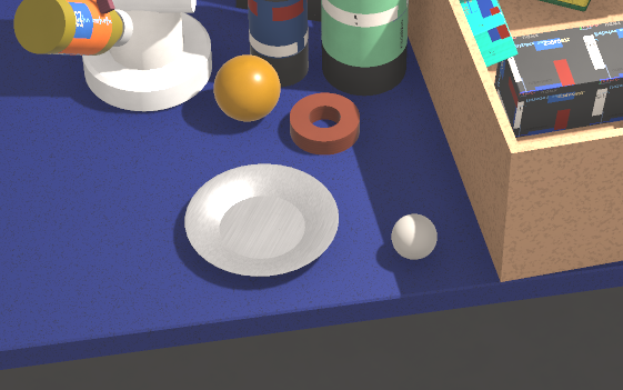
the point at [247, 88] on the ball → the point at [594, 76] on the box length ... 0.3 metres
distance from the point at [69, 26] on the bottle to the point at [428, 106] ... 0.6 metres
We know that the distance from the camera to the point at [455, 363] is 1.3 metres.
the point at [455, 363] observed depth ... 1.3 metres
